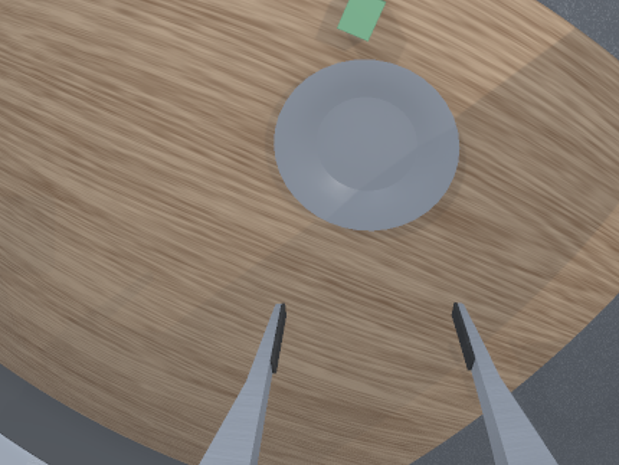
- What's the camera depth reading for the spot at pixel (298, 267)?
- 43.4 cm
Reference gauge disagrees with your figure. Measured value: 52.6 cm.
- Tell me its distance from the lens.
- 52.6 cm
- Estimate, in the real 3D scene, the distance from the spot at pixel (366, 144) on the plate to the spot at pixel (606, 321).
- 189.9 cm
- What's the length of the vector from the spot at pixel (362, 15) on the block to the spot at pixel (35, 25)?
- 42 cm
